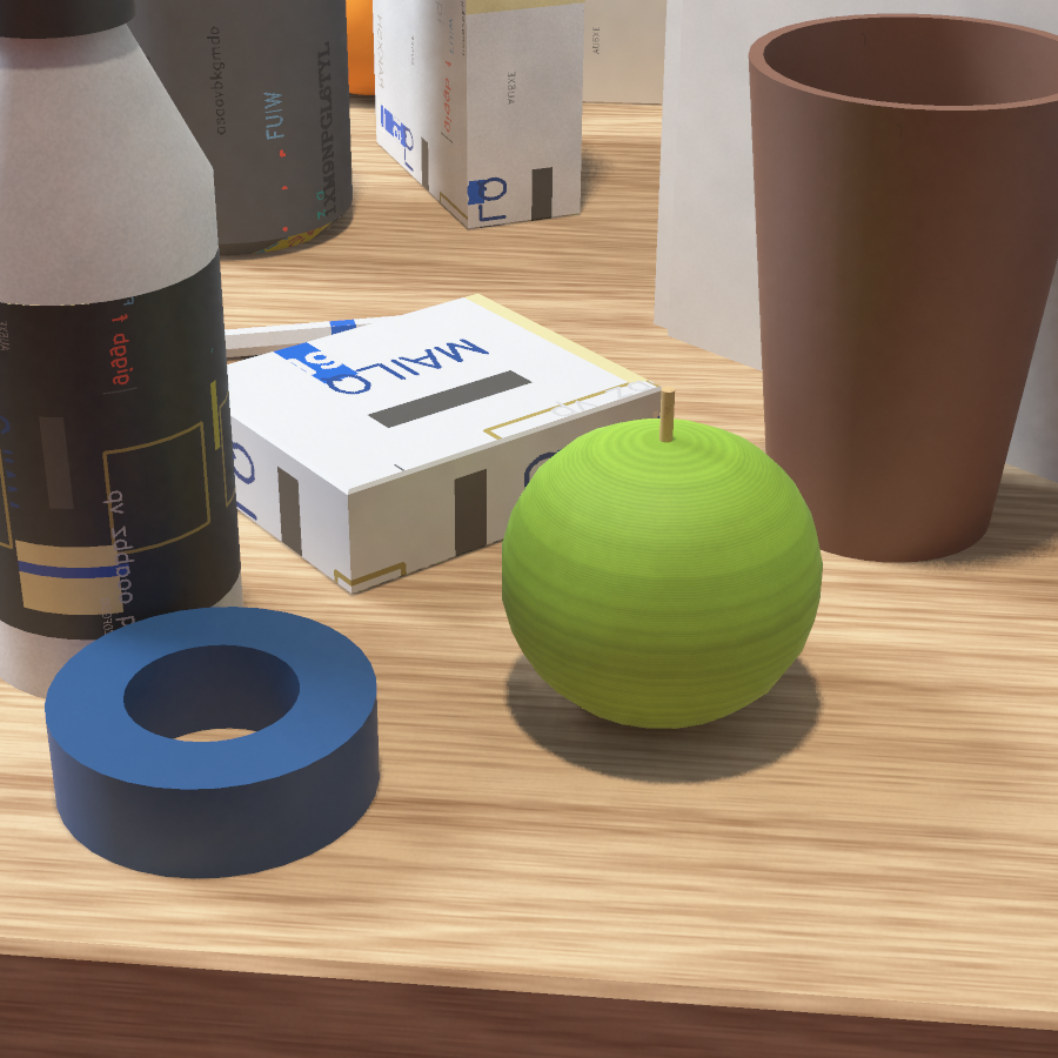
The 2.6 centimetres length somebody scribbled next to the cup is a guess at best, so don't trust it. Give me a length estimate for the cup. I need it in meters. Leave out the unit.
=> 0.12
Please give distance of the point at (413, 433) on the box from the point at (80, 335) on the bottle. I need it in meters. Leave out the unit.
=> 0.104
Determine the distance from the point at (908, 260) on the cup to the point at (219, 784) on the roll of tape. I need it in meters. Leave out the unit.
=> 0.174
